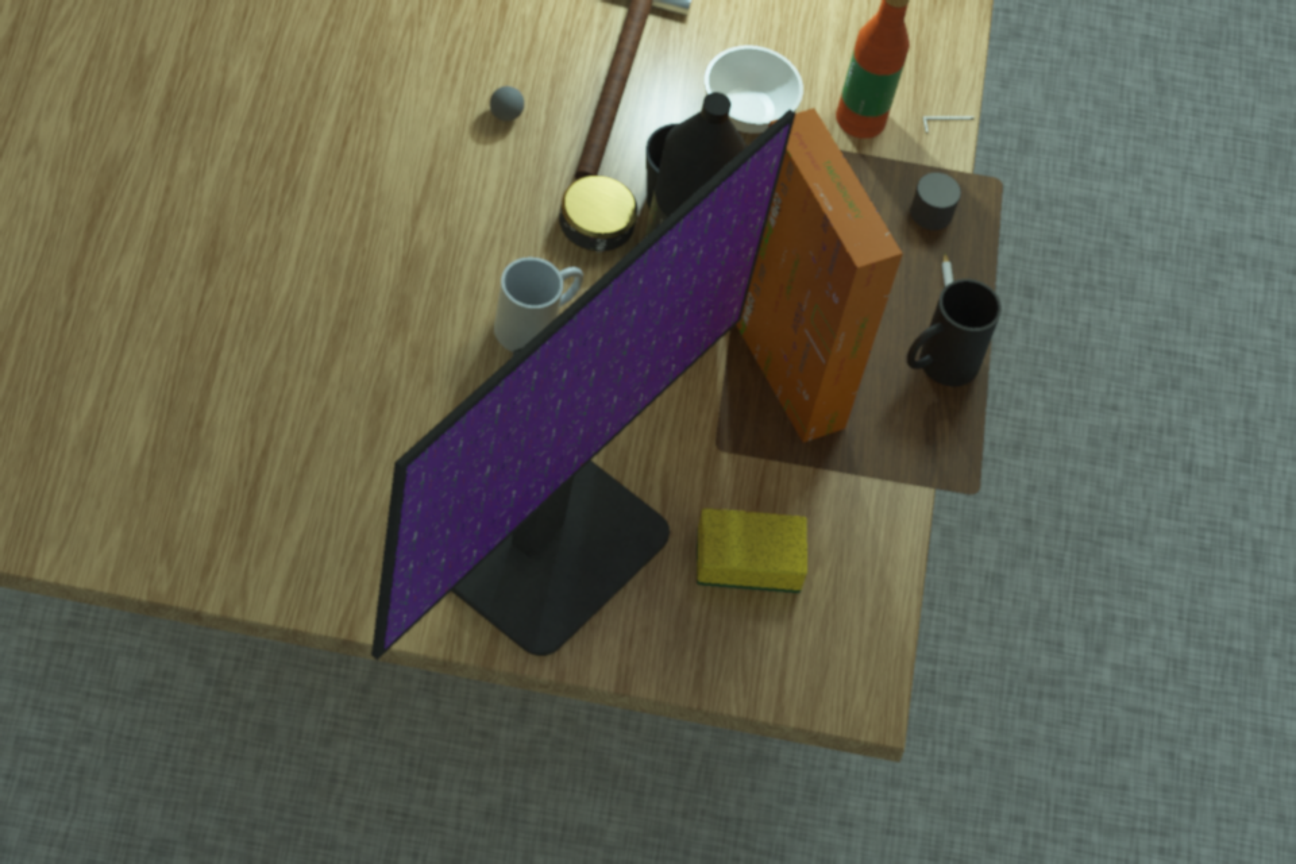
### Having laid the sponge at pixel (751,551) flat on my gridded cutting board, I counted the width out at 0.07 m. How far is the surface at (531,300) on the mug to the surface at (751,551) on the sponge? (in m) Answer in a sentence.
Going straight from the surface at (531,300) on the mug to the surface at (751,551) on the sponge covers 0.34 m.

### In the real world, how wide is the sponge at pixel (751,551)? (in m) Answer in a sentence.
The sponge at pixel (751,551) has a width of 0.07 m.

